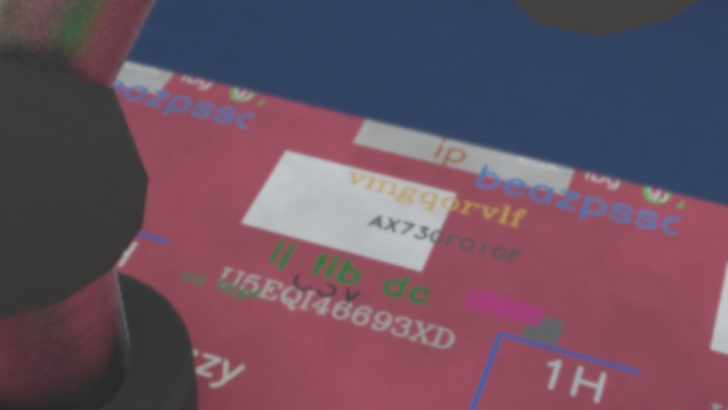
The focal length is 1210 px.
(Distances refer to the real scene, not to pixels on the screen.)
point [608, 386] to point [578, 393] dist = 0.6 inches
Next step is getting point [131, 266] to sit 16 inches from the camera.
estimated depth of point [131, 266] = 22.9 inches
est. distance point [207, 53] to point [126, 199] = 54.1 inches
